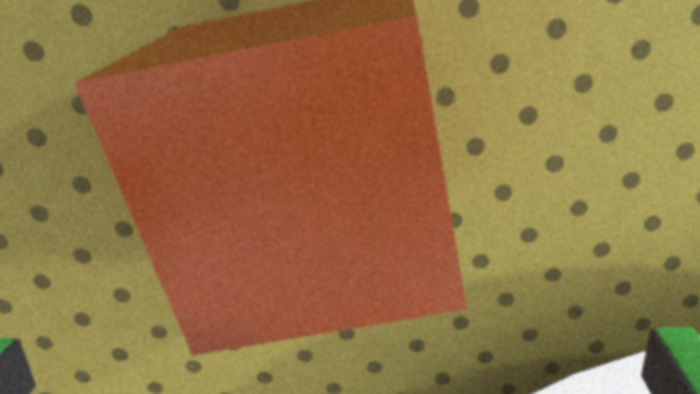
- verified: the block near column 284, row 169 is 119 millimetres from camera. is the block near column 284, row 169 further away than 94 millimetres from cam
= Yes
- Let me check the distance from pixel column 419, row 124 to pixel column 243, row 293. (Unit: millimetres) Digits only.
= 52
